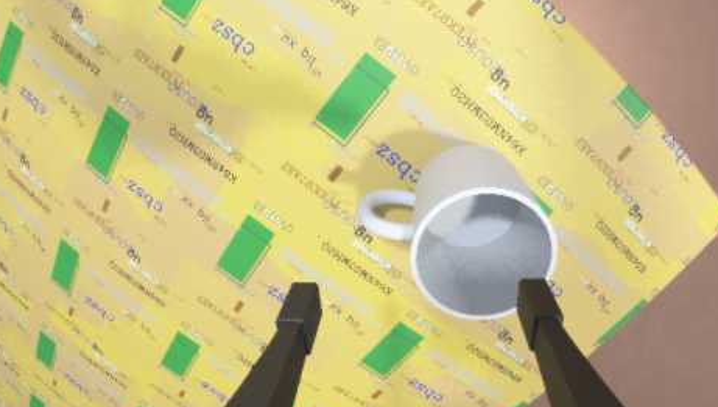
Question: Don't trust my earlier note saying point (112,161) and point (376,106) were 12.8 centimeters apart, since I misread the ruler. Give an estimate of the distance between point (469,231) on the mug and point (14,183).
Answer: 45.2 centimeters.

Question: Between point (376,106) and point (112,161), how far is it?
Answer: 23.4 centimeters.

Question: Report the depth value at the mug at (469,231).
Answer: 34.1 centimeters.

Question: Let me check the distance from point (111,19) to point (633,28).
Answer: 100.7 centimeters.

